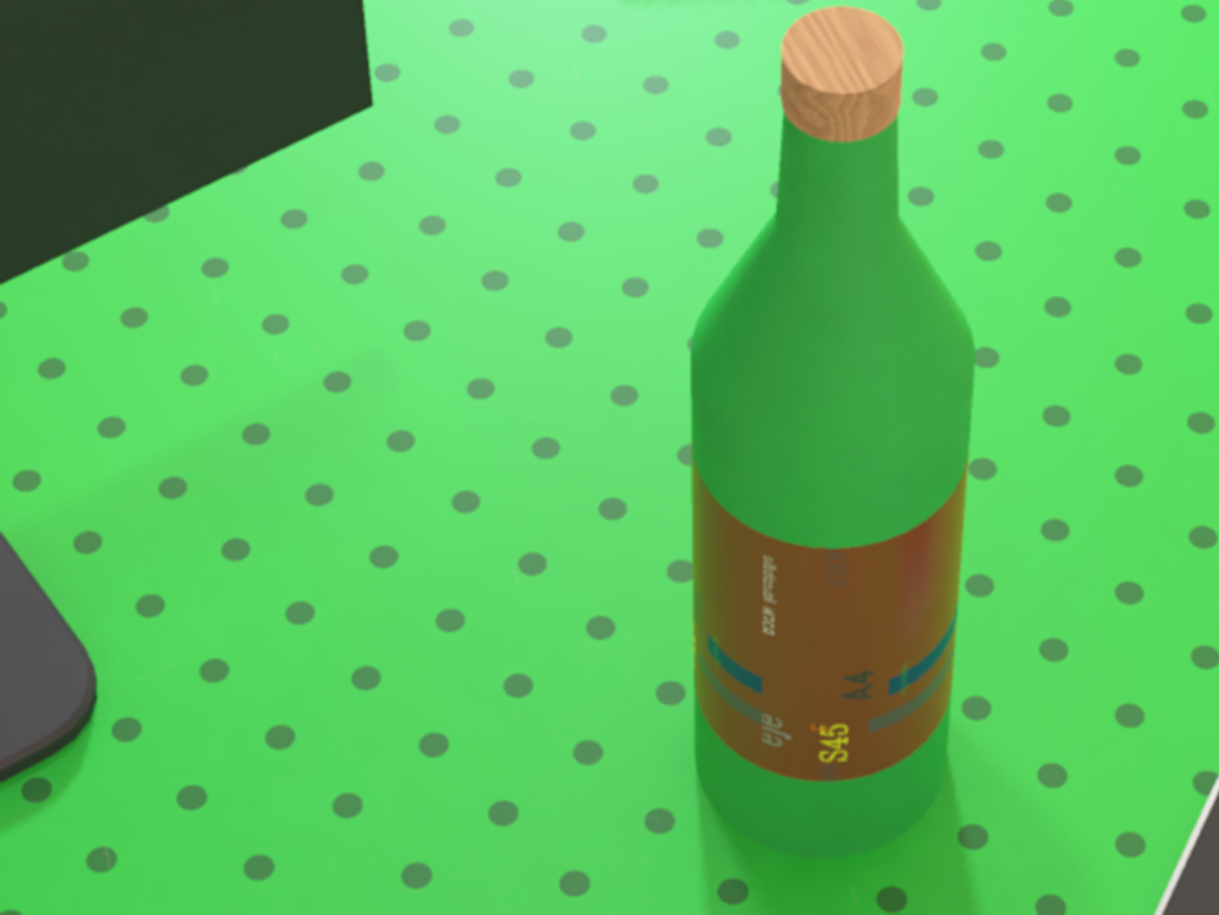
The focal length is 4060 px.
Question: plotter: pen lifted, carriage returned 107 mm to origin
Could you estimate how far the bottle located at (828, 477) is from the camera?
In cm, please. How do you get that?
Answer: Real size ≈ 7.4 cm
Opposite edges: (691, 432), (969, 432)
Size in the image = 969 − 691 = 278 px
Depth = focal length × real size / size in the image = 4060 × 7.4 / 278 = 108.1 cm
